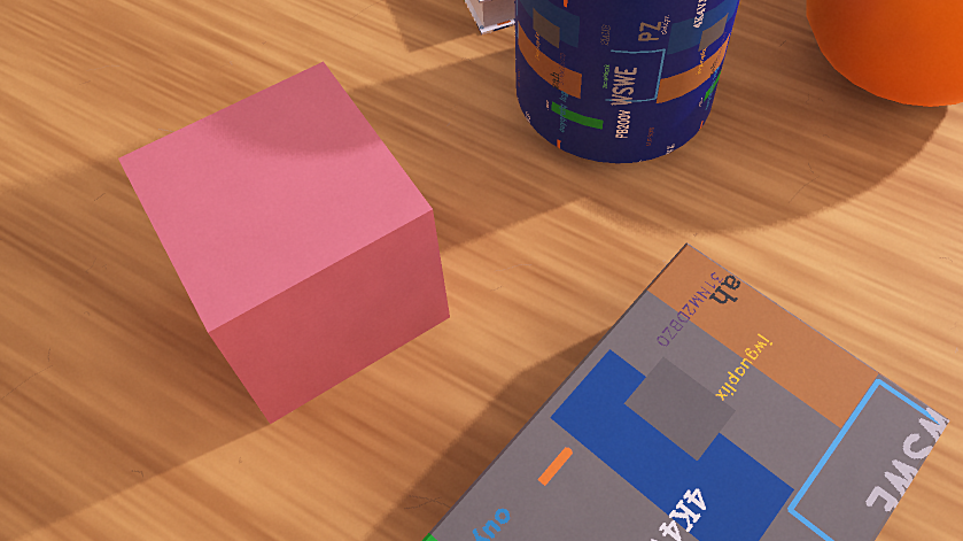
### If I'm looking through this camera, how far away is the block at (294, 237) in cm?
19 cm.

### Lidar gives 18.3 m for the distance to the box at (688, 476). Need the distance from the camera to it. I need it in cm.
18.3 m can't be right. It looks like about 18.3 cm.

